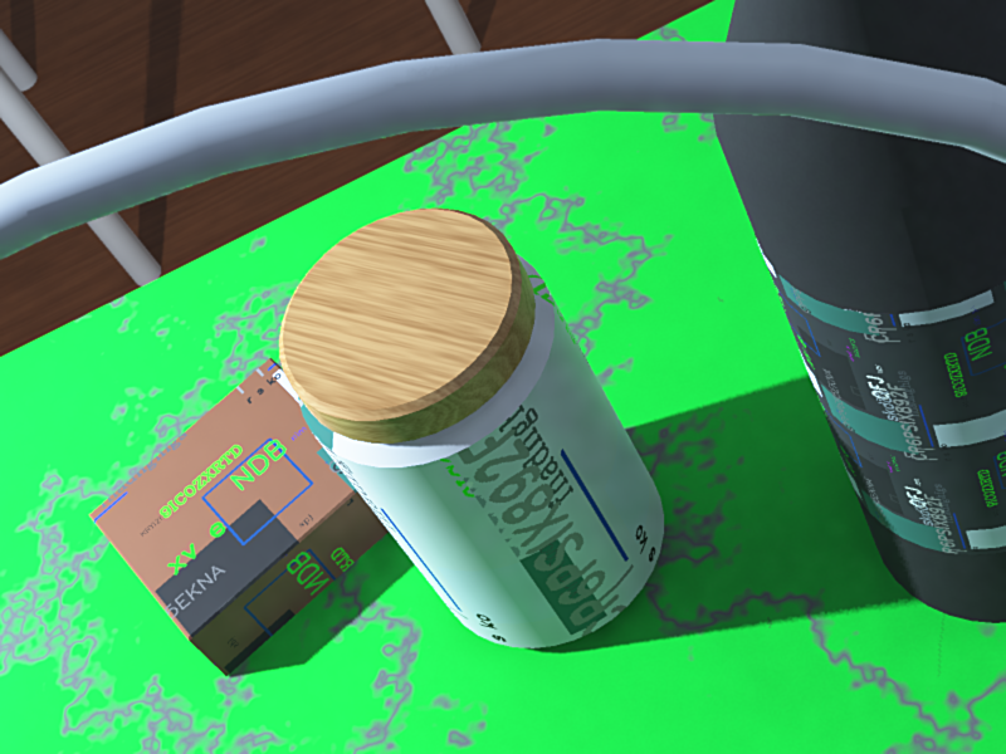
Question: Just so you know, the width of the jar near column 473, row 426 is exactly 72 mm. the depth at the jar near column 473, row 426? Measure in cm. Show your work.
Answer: Actual size = 7.2 cm (as stated)
Endpoints: (373, 509), (580, 349)
Size in pixels = √((580 − 373)² + (509 − 349)²) = 262 px
Focal length ≈ 1880 px
Depth = focal length × actual size ÷ size in pixels = 1880 × 7.2 ÷ 262 = 51.7 cm
